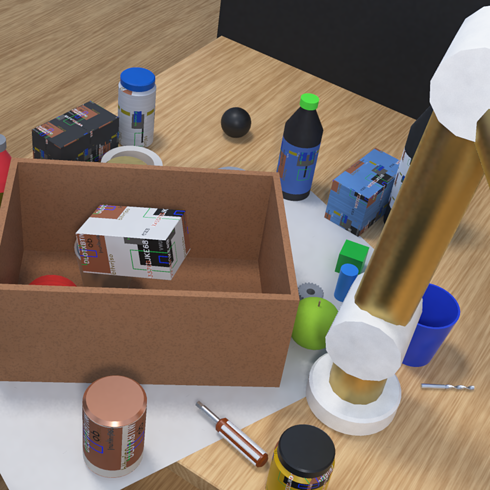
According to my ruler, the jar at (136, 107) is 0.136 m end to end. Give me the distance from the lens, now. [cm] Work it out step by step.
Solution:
Actual size ≈ 13.6 cm (as stated)
Edge pixels: (134, 145), (138, 67)
Size in pixels = sqrt((138 - 134)^2 + (145 - 67)^2) = 78 px
Focal length ≈ 860 px
Distance = focal length * actual size / size in pixels = 860 * 13.6 / 78 = 149.9 cm
